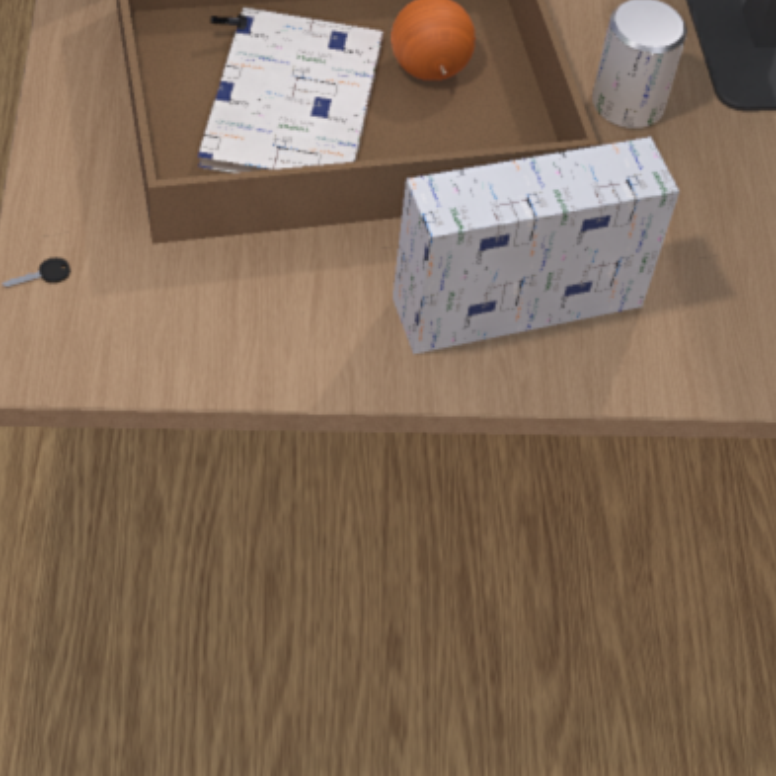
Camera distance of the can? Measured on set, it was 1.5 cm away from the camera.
That 1.5 cm doesn't fit this picture. I'd estimate 1.49 m.
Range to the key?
1.36 m
